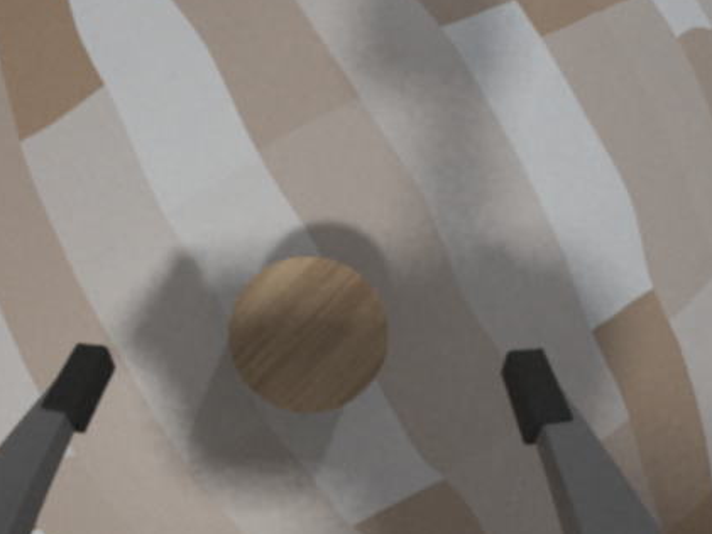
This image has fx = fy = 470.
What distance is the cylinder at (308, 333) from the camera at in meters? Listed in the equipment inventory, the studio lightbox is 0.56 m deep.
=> ~0.13 m
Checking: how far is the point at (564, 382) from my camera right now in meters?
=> ~0.18 m
